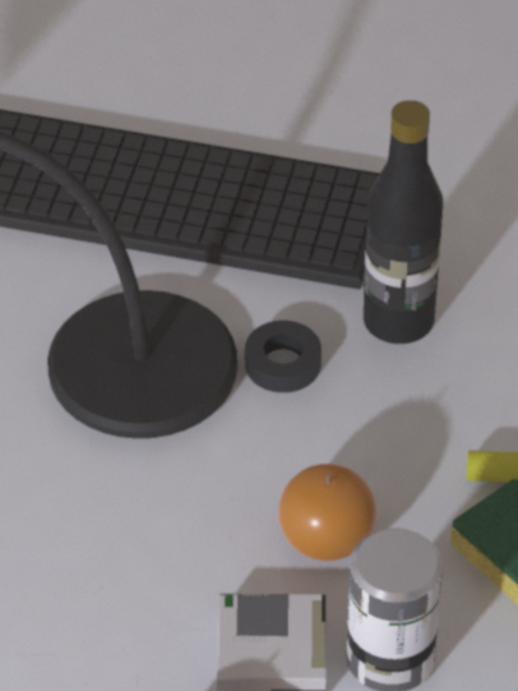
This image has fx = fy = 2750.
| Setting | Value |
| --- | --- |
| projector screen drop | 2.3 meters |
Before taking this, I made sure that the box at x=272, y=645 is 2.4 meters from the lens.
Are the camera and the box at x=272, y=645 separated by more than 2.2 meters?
Yes

